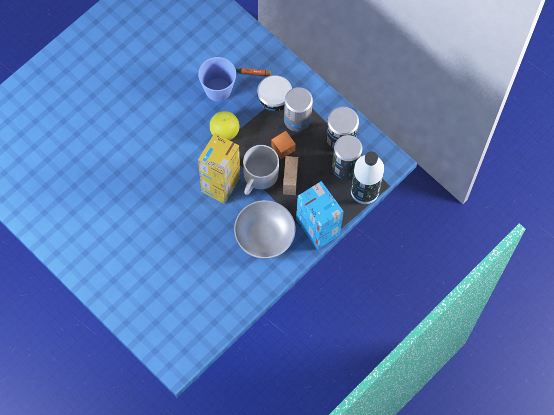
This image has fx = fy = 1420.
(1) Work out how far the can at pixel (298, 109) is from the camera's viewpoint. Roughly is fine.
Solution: around 3.3 m
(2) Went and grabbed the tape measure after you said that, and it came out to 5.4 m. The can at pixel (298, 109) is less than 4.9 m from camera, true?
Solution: no
